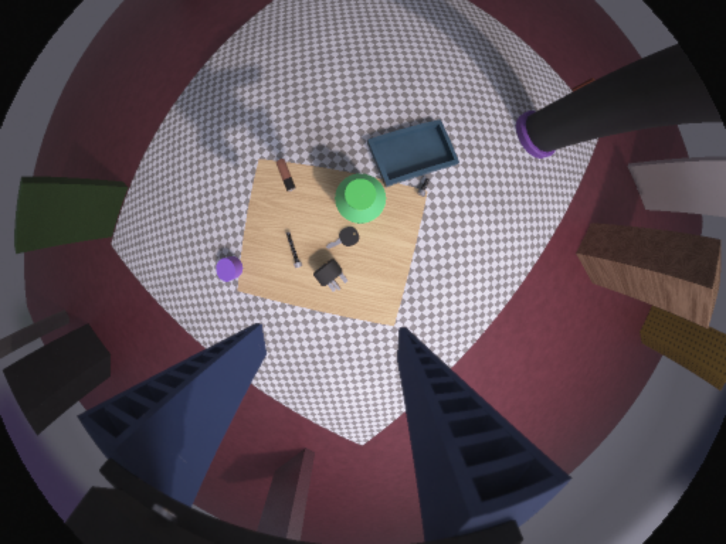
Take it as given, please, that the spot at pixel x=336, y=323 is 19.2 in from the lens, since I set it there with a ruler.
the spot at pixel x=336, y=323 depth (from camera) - 19.2 in
